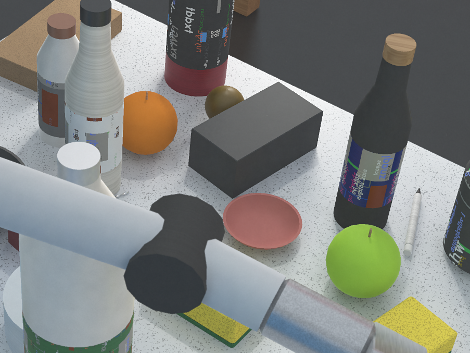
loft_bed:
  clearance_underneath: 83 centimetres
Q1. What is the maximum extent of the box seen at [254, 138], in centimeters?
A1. 15.4 cm.

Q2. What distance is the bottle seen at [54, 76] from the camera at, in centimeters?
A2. 119.8 cm.

